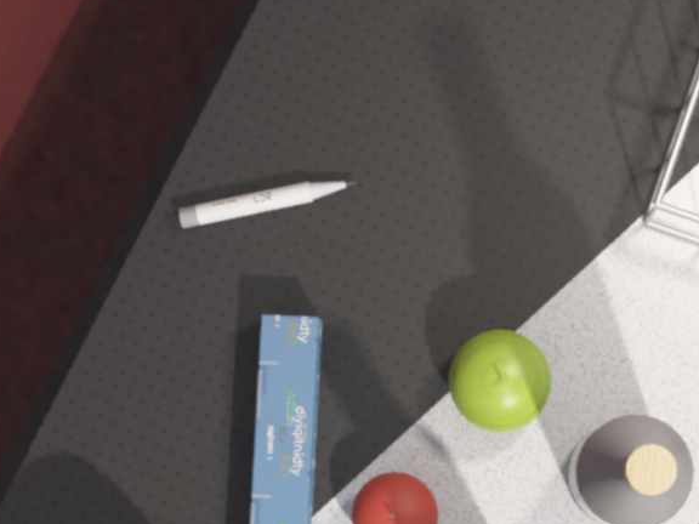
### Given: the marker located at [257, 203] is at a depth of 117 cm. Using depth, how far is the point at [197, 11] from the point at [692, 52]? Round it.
60 cm

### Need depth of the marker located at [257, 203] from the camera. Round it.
117 cm

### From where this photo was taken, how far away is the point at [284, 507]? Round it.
113 cm

